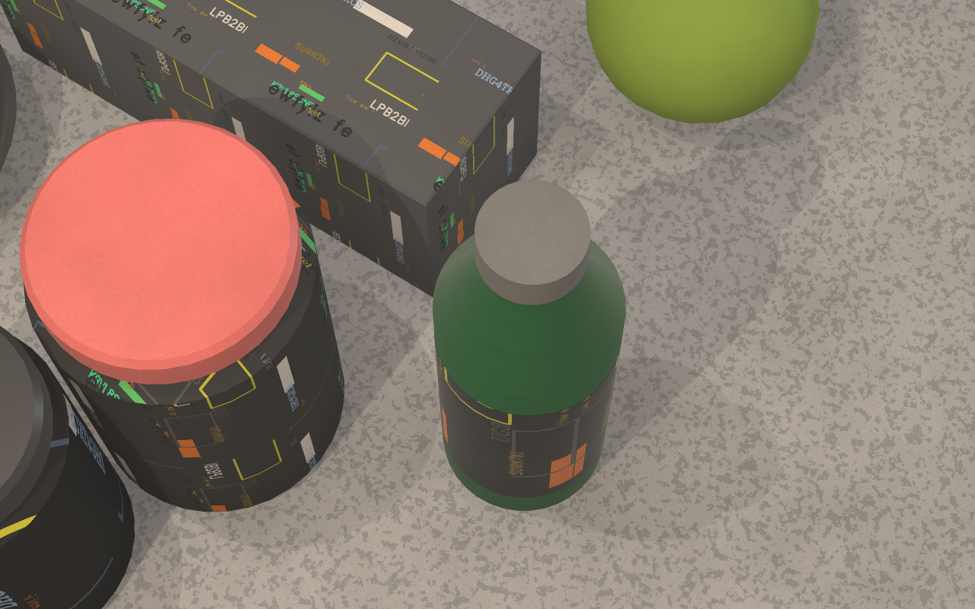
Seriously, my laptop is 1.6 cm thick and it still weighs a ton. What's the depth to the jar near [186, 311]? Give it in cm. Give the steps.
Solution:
Real span ~ 8.2 cm
Edges: (70, 389), (313, 236)
Apparent span = sqrt((313 - 70)**2 + (389 - 236)**2) = 287 px
Focal length ~ 1760 px
Distance = focal length * real span / apparent span = 1760 * 8.2 / 287 = 50.3 cm
